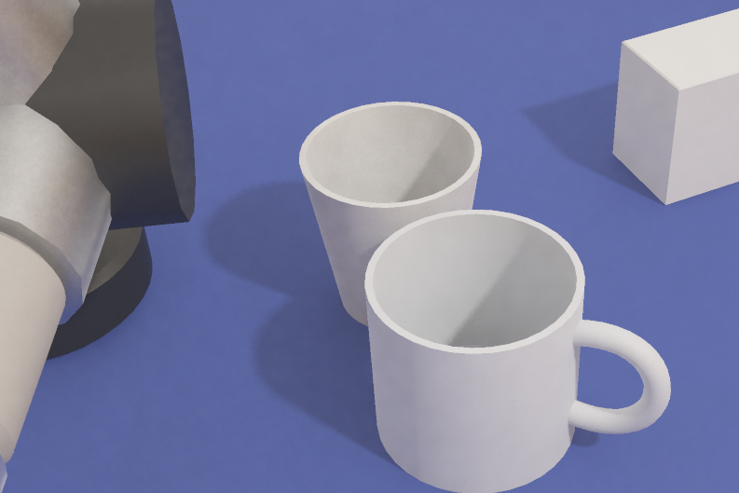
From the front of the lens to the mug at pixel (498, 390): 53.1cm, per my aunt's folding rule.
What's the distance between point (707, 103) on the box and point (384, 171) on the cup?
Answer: Approx. 19cm.
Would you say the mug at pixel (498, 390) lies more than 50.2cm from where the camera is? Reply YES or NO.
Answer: YES.
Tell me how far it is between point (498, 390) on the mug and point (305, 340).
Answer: Approx. 16.2cm.
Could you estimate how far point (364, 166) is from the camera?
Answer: Approx. 67.8cm.
